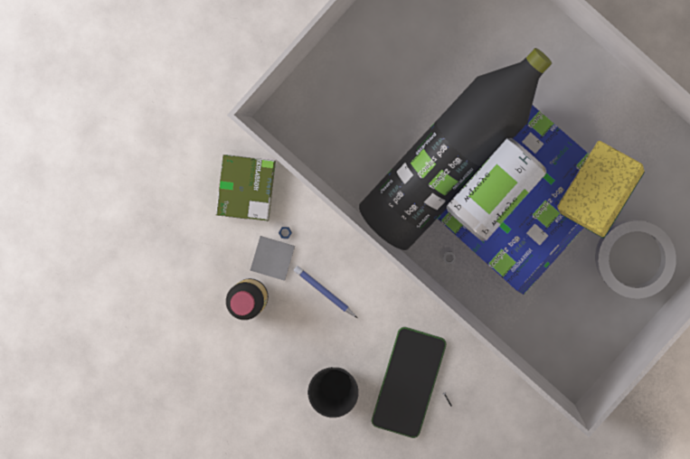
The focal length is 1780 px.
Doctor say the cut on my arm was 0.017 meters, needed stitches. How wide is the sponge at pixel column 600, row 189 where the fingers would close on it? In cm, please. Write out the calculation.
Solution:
Depth ≈ 228.0 cm
Edge pixels: (577, 174), (625, 203)
Size in the image = √((625 − 577)² + (203 − 174)²) = 56 px
Physical size = depth × size in the image / focal length = 228.0 × 56 / 1780 = 7.2 cm
